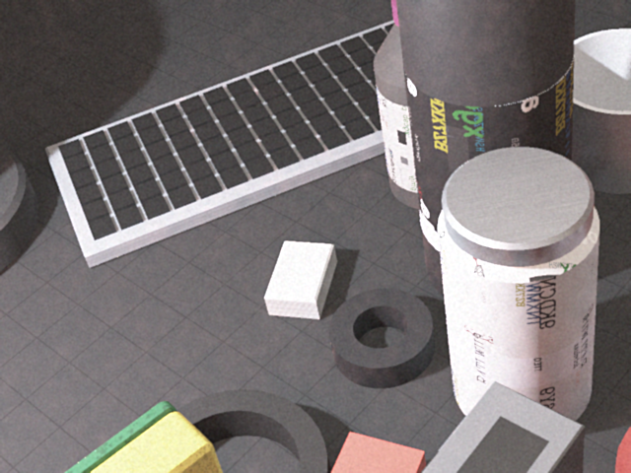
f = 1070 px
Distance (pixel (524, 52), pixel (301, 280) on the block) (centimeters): 21
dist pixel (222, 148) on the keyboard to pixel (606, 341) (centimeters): 30
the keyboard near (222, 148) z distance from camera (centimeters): 76
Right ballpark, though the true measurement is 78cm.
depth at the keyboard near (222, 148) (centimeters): 78
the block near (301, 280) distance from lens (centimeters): 67
